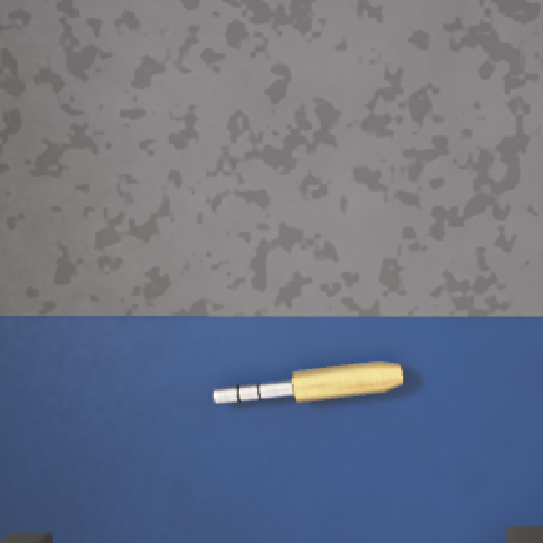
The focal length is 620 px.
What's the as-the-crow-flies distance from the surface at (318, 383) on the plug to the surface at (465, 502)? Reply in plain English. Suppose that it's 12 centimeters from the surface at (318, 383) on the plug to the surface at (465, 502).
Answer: The segment joining the surface at (318, 383) on the plug and the surface at (465, 502) has a length of 12 centimeters.
